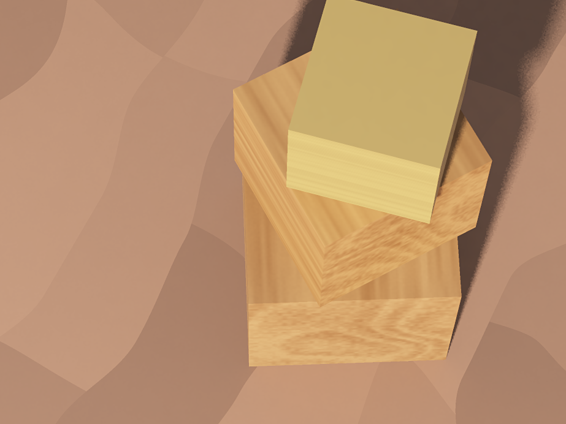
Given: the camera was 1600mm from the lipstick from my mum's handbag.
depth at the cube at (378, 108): 440mm
